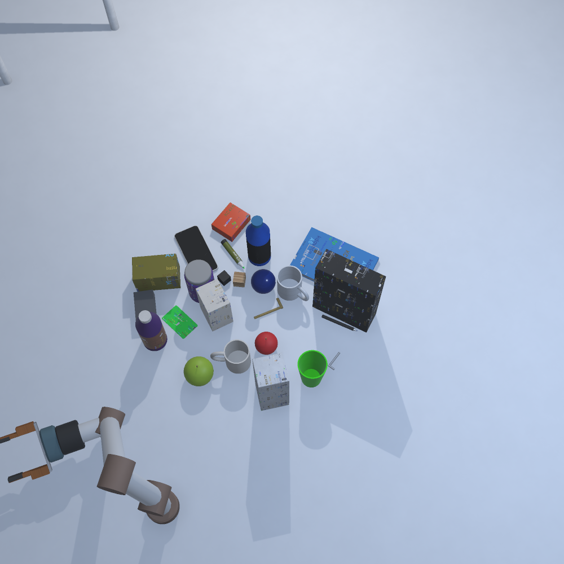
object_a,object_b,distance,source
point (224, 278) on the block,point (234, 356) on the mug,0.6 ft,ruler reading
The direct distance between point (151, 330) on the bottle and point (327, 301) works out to 1.2 ft.
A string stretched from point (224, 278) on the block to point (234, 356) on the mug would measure 0.6 ft.
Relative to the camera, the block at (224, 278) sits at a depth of 5.8 ft.
